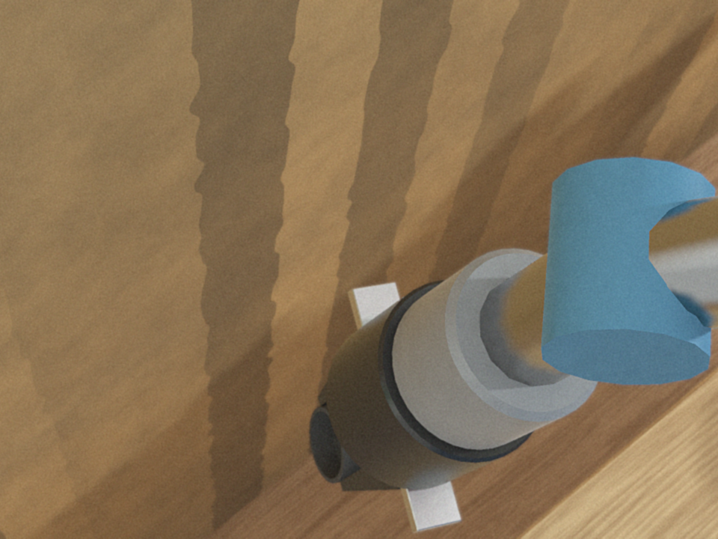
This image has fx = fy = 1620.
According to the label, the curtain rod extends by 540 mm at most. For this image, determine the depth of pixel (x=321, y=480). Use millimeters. 1626
